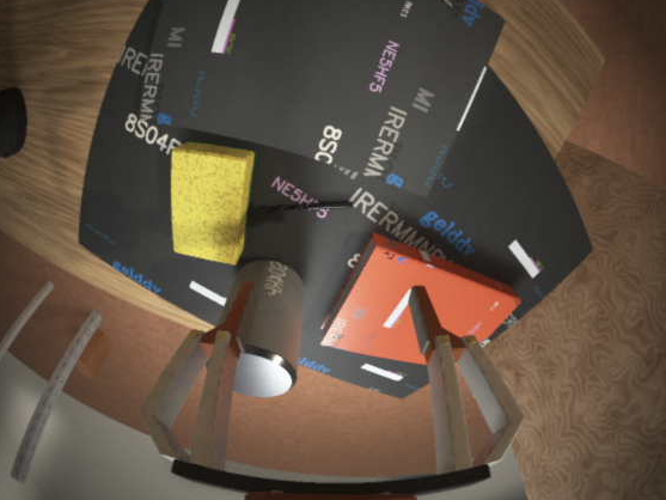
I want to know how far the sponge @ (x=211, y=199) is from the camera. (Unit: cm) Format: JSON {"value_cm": 19.3}
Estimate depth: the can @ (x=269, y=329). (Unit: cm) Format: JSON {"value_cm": 19}
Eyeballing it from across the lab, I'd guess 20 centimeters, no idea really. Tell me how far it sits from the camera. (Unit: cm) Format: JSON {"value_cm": 19}
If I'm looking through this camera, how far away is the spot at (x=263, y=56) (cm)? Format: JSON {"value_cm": 14.8}
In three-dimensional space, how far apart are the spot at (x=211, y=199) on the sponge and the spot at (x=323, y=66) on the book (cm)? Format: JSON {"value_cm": 12.5}
